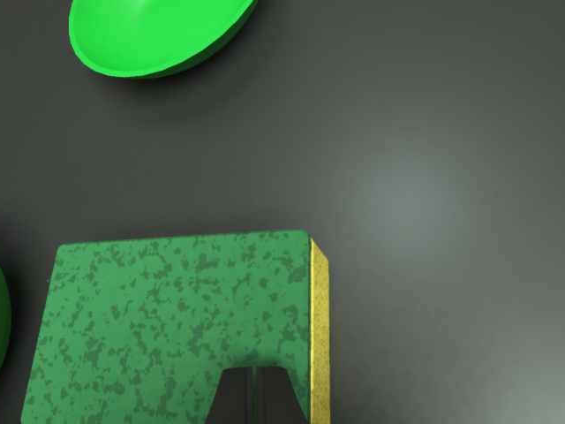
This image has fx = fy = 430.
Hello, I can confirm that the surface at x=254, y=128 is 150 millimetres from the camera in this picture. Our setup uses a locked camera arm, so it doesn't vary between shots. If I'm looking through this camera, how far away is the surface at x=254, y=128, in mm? 150 millimetres
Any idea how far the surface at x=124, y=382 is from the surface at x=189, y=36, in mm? About 132 millimetres
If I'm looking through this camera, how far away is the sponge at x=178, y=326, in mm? About 103 millimetres
